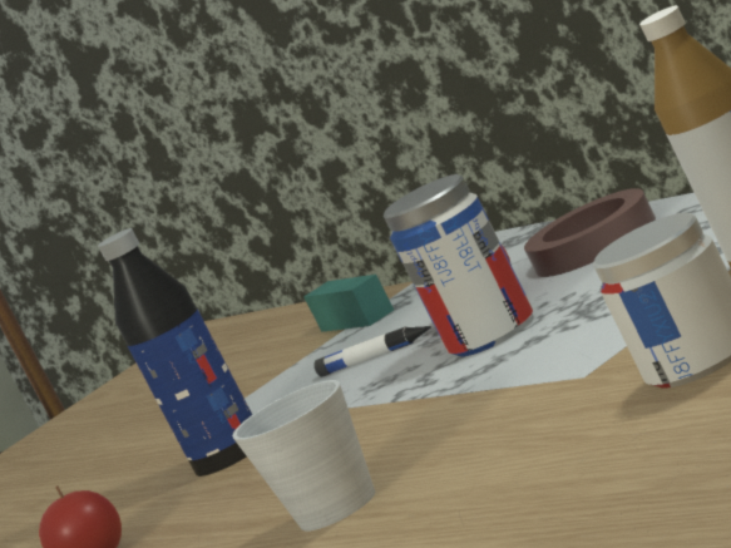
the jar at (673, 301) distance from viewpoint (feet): 7
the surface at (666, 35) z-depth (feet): 7.5
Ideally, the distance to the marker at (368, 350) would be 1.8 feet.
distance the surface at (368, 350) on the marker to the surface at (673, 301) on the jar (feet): 1.8
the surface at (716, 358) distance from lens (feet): 7
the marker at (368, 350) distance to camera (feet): 8.7
